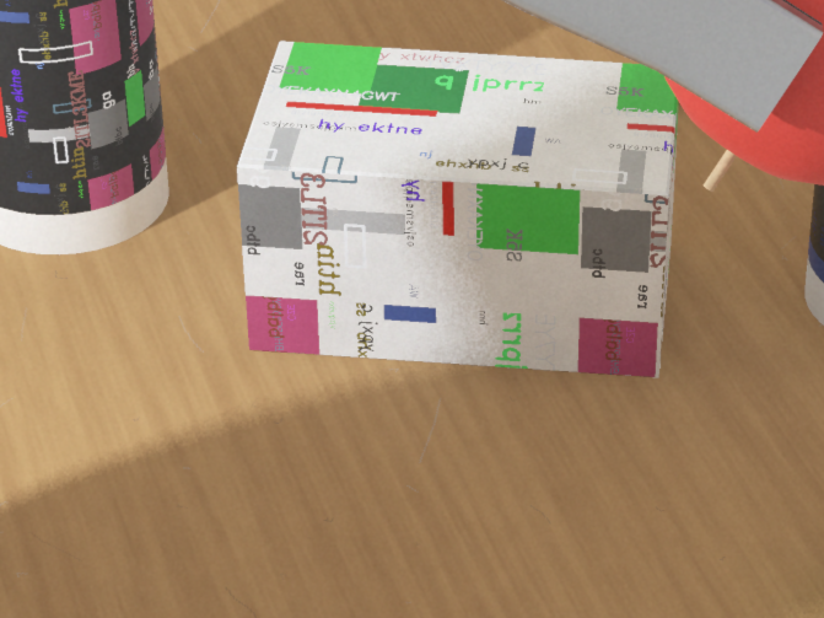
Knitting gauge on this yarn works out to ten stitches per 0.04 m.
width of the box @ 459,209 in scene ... 0.124 m.
